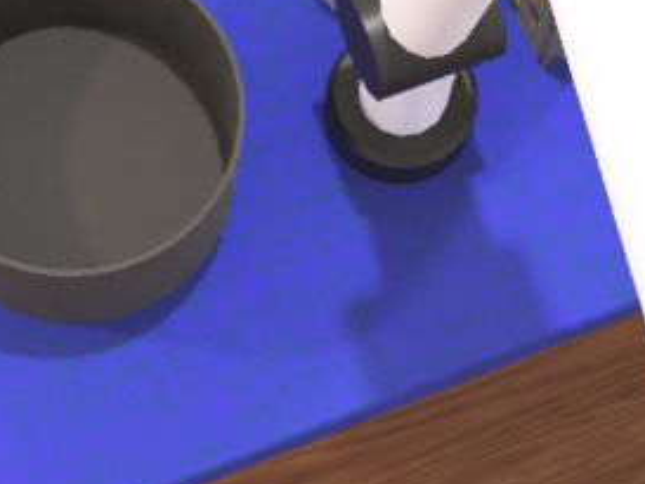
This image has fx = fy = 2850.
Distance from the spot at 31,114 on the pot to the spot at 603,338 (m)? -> From the spot at 31,114 on the pot to the spot at 603,338 it is 0.78 m.
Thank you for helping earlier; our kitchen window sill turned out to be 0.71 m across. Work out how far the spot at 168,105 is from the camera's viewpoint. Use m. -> The range from the camera to the spot at 168,105 is 1.49 m.
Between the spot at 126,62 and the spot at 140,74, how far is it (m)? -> Taking depth into account, the spot at 140,74 and the spot at 126,62 are 0.01 m apart.
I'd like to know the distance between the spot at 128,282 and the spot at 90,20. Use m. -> The 3D distance between the spot at 128,282 and the spot at 90,20 comes to 0.17 m.
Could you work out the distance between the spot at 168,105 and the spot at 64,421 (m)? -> The segment joining the spot at 168,105 and the spot at 64,421 has a length of 0.18 m.
